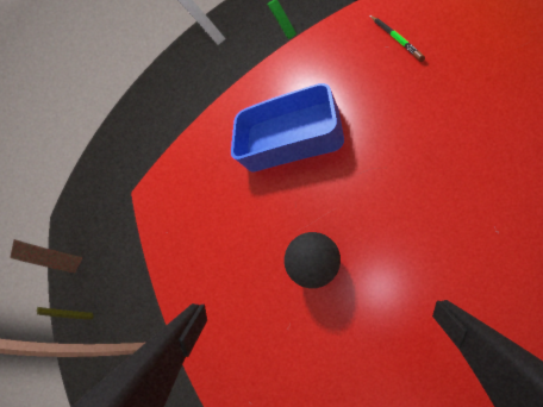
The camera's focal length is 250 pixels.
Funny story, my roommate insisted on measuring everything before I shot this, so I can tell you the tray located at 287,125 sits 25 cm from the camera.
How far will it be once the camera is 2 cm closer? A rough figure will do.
23 cm
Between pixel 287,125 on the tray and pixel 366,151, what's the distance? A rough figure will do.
about 9 cm
